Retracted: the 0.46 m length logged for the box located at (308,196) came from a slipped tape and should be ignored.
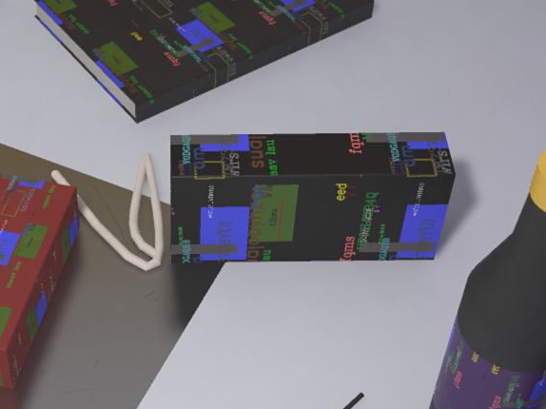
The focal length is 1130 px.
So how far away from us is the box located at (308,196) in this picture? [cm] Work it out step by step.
Physical size ≈ 18.0 cm
Edge pixels: (170, 198), (449, 195)
Apparent size = sqrt((449 - 170)^2 + (198 - 195)^2) = 279 px
Distance = focal length * physical size / apparent size = 1130 * 18.0 / 279 = 72.9 cm
